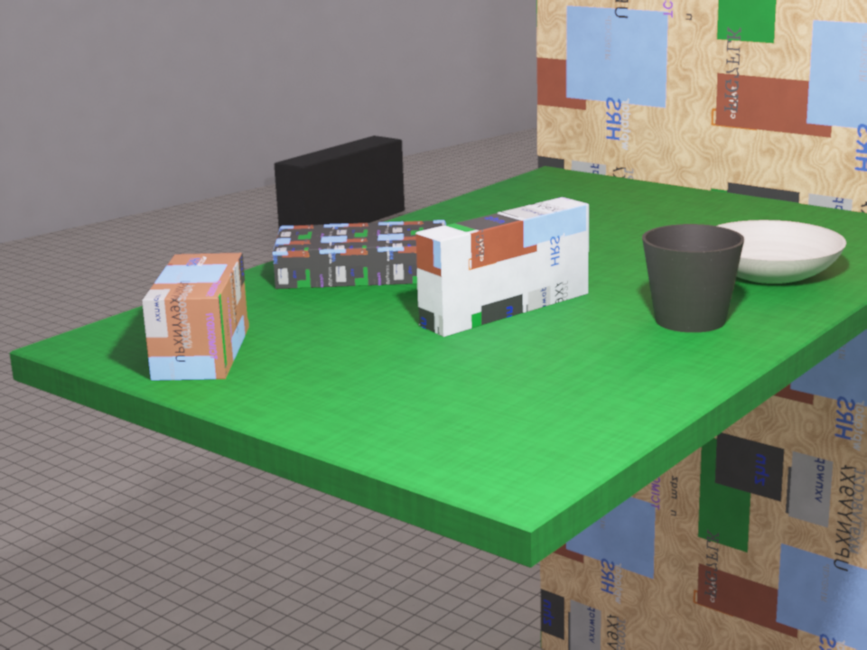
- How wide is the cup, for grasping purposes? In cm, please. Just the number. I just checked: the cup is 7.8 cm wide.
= 7.8
